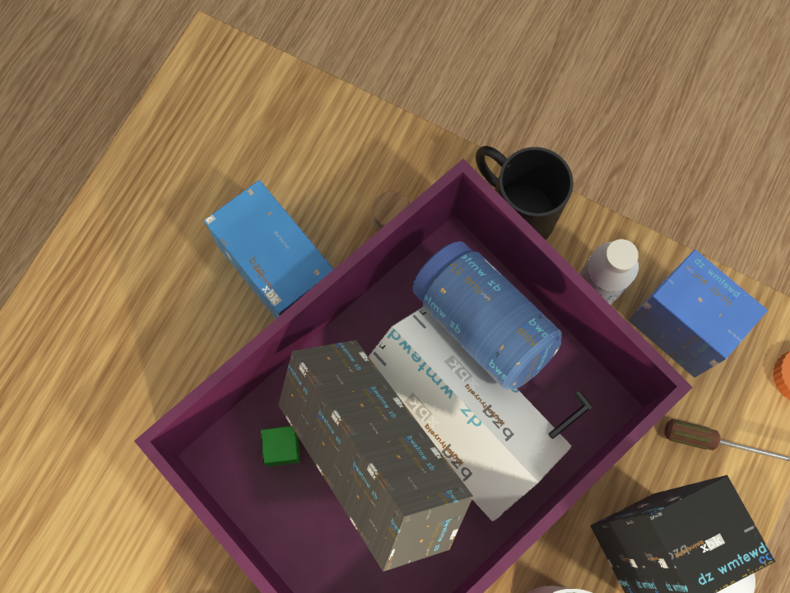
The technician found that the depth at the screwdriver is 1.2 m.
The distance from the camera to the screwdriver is 1.2 m.
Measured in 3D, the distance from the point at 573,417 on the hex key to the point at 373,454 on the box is 0.28 m.
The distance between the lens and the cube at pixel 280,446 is 1.17 m.
